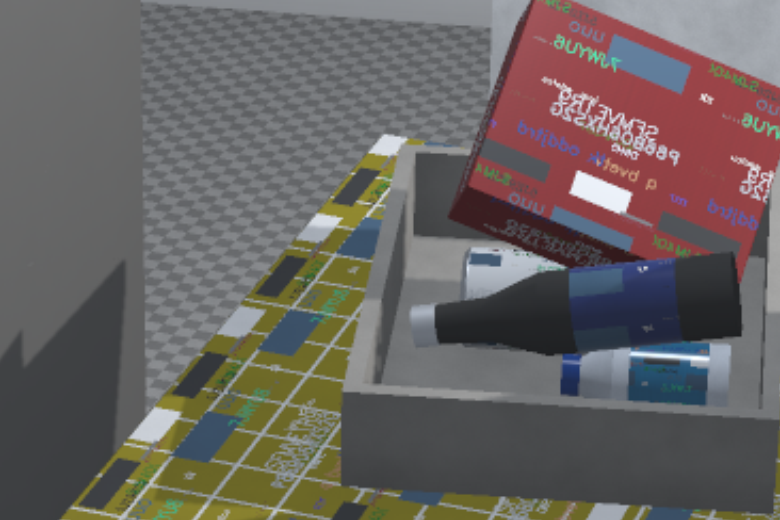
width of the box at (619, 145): 0.21 m
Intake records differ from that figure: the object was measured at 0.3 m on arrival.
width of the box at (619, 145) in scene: 0.3 m
